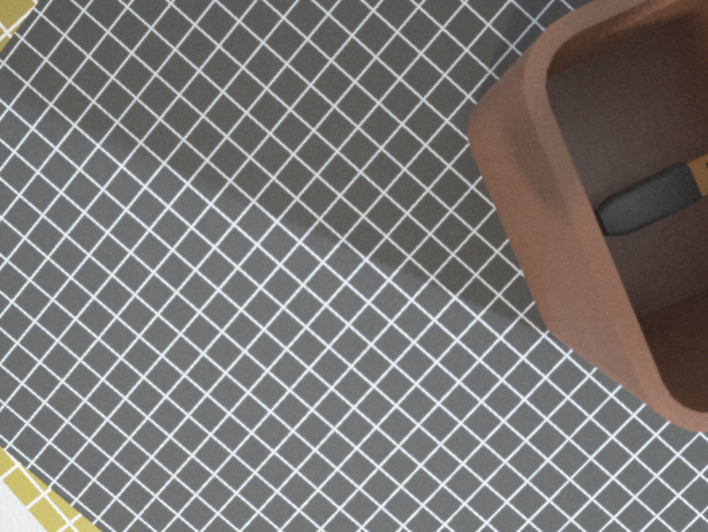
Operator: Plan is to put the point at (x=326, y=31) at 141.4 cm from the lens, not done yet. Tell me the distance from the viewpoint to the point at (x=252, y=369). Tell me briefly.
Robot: It's 21.9 cm away.
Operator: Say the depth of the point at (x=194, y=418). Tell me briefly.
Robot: About 22.2 cm.
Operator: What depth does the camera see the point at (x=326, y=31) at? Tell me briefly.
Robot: Somewhere near 20.7 cm.
